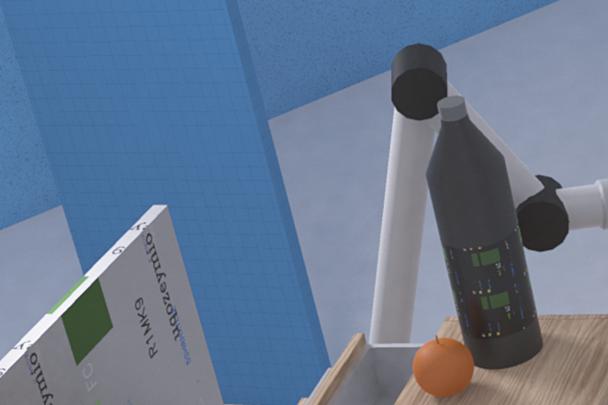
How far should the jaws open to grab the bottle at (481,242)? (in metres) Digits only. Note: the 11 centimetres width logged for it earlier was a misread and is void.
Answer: 0.09
